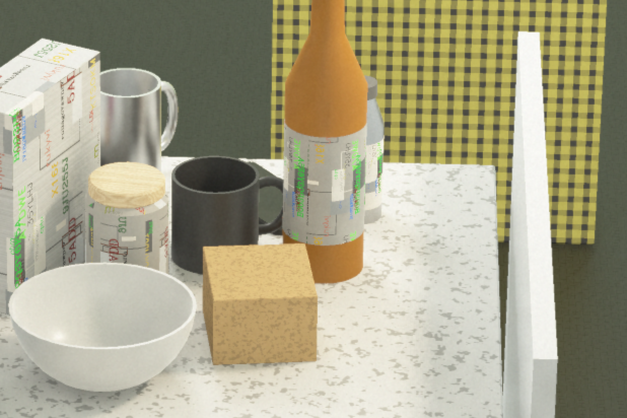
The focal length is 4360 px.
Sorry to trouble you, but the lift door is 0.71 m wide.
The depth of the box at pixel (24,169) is 3.94 m.
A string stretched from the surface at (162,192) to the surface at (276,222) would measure 0.16 m.
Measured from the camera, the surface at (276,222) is 4.1 m away.
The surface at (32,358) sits 3.84 m from the camera.
